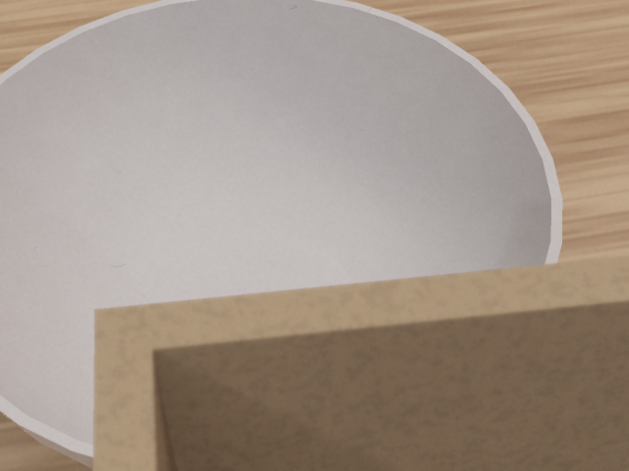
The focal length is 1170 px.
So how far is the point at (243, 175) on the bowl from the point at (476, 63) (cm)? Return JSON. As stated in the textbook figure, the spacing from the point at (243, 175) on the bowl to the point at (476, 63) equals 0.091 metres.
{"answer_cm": 9.1}
